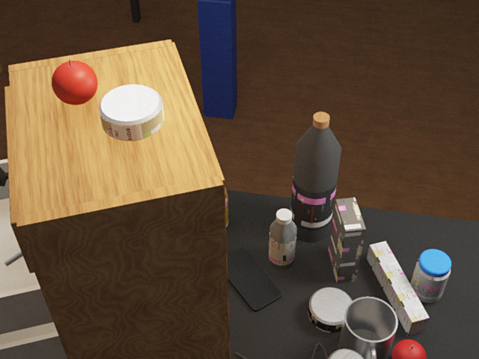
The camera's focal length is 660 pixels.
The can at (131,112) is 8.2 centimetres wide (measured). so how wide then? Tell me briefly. The physical width of the can at (131,112) comes out to 8.2 centimetres.
